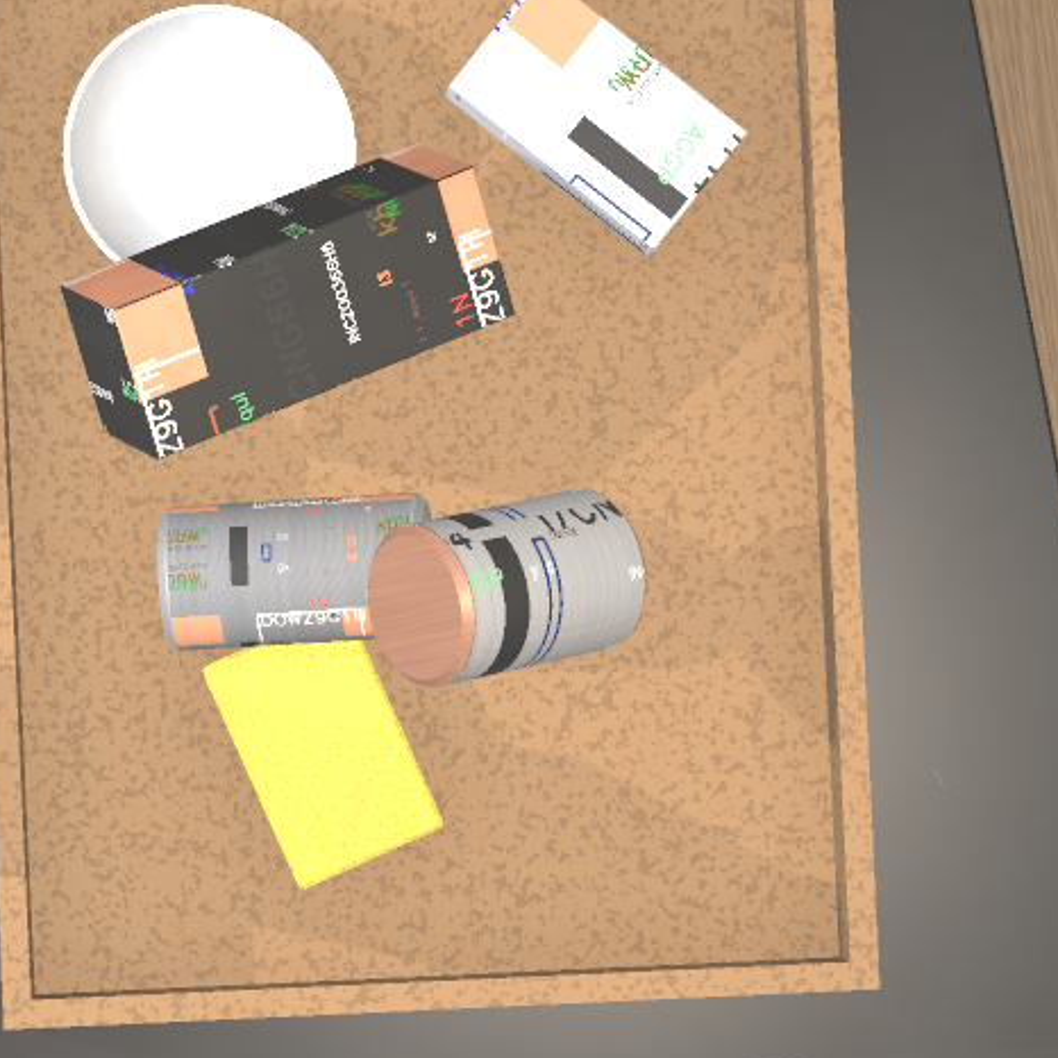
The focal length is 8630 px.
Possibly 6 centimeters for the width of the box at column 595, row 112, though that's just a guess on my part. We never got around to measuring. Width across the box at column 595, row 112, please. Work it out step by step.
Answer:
Distance ≈ 393.8 cm
Edges: (545, 176), (643, 51)
Size in pixels = √((643 − 545)² + (176 − 51)²) = 159 px
Physical size = distance × size in pixels ÷ focal length = 393.8 × 159 ÷ 8630 = 7.3 cm
